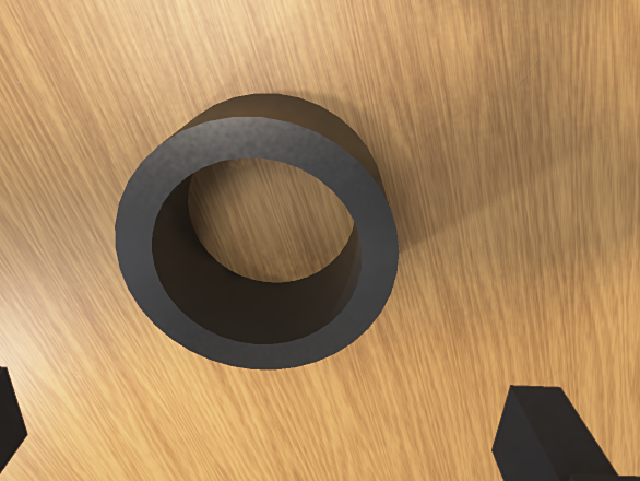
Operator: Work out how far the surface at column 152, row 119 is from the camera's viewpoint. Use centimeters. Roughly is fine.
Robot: 20 cm
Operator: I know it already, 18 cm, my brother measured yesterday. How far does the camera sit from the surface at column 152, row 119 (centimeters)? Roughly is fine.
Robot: 18 cm
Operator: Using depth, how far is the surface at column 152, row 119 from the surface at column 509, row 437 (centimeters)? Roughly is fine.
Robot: 16 cm
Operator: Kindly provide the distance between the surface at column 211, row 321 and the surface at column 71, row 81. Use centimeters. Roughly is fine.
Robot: 10 cm
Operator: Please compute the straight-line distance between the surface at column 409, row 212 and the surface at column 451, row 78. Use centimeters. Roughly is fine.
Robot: 5 cm
